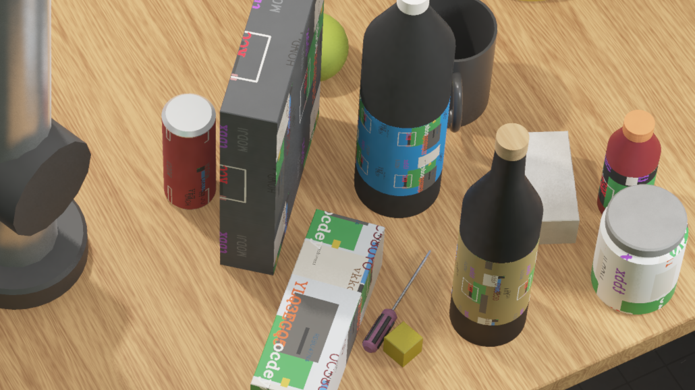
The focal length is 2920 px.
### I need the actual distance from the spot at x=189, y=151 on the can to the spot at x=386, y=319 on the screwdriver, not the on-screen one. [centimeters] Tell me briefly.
Estimated: 25 cm.

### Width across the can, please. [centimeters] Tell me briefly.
5 cm wide.

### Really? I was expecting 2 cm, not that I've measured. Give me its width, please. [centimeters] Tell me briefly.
roughly 5 cm

